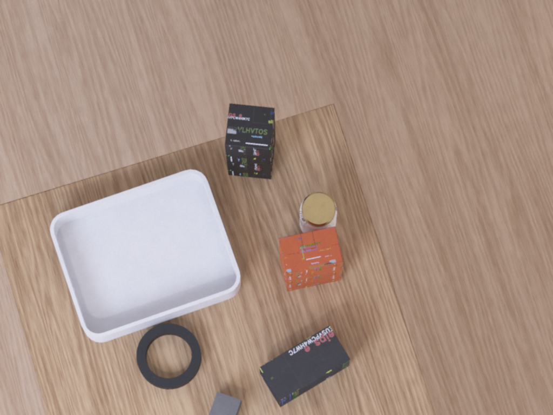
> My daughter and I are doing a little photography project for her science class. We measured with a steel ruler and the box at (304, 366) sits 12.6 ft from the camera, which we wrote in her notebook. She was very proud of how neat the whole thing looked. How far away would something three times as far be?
37.8 ft
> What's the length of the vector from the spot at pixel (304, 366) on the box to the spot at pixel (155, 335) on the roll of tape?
0.9 ft
